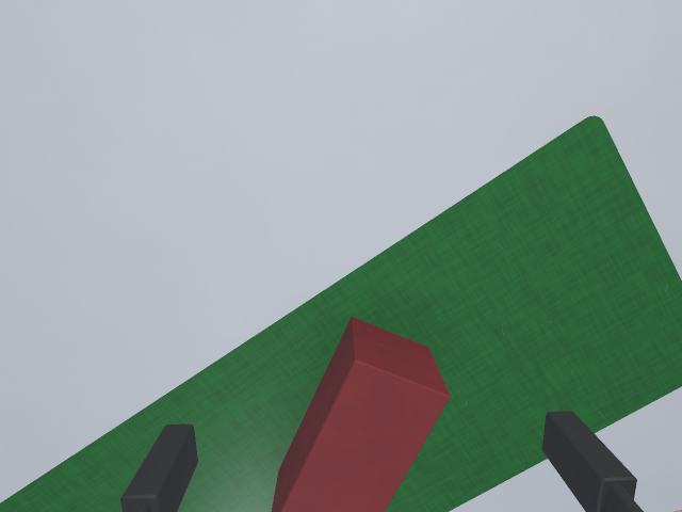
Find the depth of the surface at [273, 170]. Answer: 26.1 cm
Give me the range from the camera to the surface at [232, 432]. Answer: 31.1 cm
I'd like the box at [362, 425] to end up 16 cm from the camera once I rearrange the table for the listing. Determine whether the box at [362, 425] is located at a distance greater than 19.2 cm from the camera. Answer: Yep
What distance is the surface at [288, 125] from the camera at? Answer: 25.4 cm
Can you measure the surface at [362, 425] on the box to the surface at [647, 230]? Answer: 22.3 cm
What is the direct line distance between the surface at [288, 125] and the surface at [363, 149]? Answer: 4.9 cm
